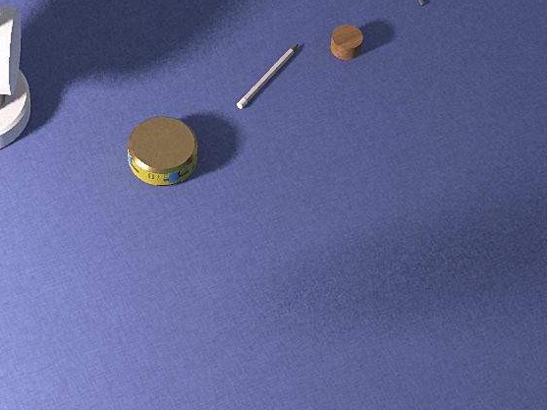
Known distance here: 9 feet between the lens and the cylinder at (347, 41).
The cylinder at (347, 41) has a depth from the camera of 9 feet.
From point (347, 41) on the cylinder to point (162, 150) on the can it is 1 foot.
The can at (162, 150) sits 9 feet from the camera.
